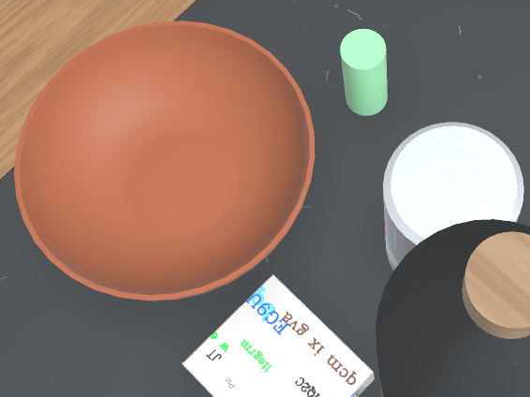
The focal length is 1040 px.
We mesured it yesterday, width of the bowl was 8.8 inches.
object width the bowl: 8.8 inches
